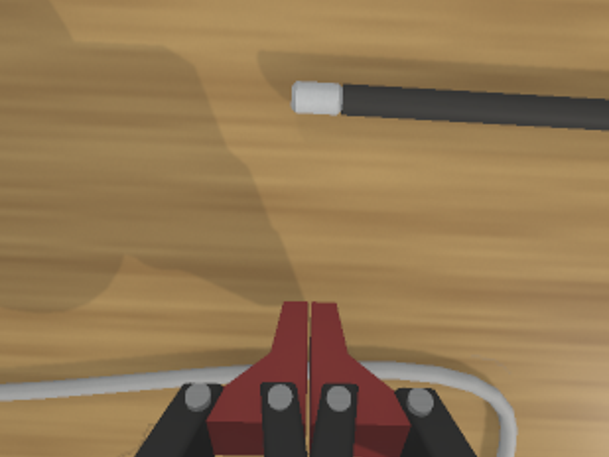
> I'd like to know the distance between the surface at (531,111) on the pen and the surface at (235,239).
Roughly 0.075 m.
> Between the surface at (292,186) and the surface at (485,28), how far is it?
My estimate is 0.057 m.
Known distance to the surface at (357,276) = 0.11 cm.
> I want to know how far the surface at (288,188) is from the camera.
0.105 m, roughly.
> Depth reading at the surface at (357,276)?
That 0.11 cm doesn't fit this picture. I'd estimate 0.113 m.
